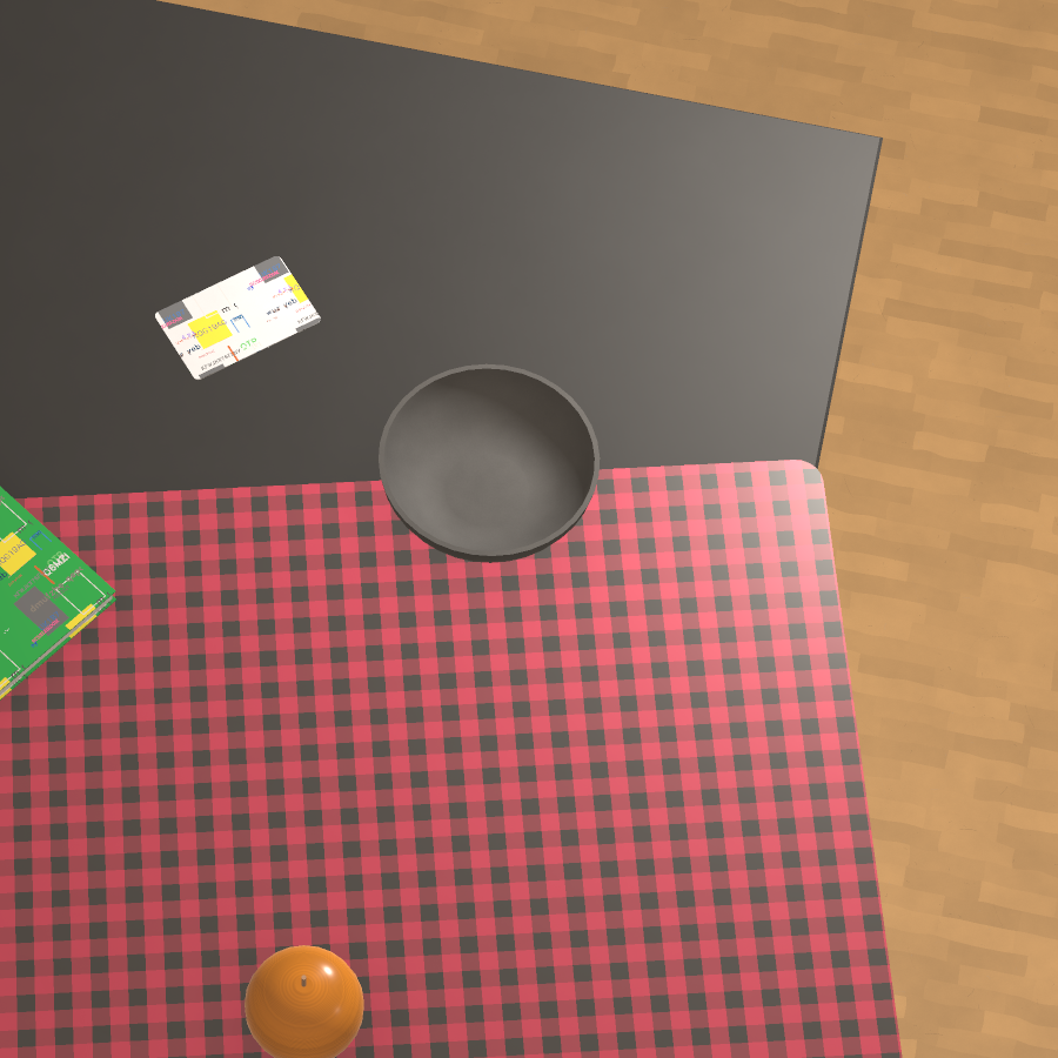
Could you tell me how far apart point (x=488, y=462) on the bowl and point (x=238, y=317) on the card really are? That's roughly 18 centimetres.
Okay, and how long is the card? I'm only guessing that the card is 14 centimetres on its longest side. It's about 9 centimetres long.
